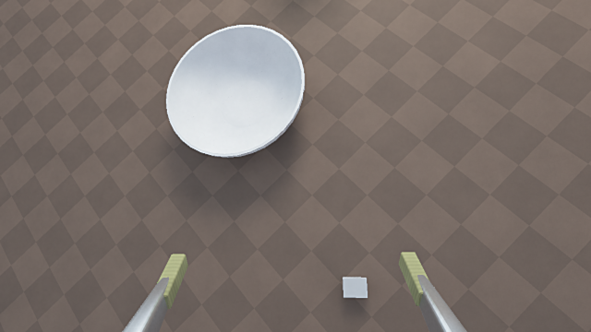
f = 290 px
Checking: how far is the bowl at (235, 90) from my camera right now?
Relative to the camera, the bowl at (235, 90) sits at a depth of 398 millimeters.
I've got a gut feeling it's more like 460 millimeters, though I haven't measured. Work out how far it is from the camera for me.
Relative to the camera, the bowl at (235, 90) sits at a depth of 398 millimeters.
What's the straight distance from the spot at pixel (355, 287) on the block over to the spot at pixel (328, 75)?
A string stretched from the spot at pixel (355, 287) on the block to the spot at pixel (328, 75) would measure 258 millimeters.
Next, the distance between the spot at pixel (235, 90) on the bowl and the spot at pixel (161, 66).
The 3D distance between the spot at pixel (235, 90) on the bowl and the spot at pixel (161, 66) comes to 135 millimeters.
